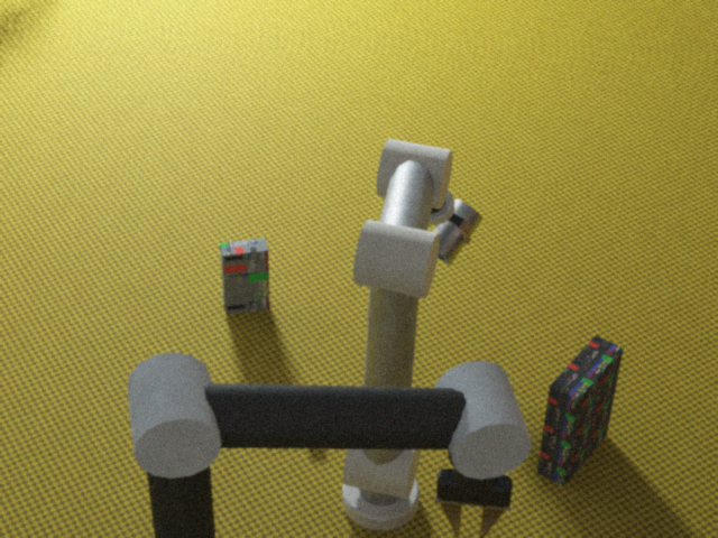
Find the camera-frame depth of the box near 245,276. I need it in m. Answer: Depth: 2.95 m.
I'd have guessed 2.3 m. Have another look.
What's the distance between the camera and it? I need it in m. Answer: 2.95 m.
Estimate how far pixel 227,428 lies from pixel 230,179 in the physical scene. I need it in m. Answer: 1.57 m or so.
